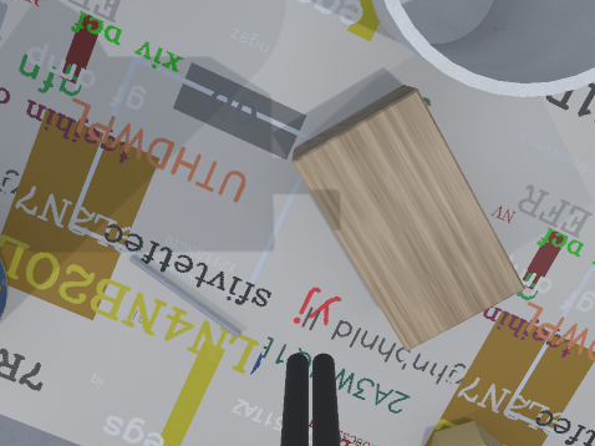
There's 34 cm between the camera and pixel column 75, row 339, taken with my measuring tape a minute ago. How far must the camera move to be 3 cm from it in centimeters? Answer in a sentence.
It works out to 31 cm.
